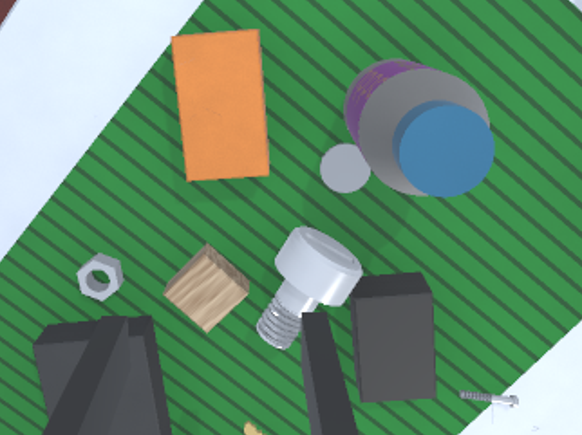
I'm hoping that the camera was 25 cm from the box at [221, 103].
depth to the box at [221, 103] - 25.9 cm
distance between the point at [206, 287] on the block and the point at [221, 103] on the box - 9.2 cm
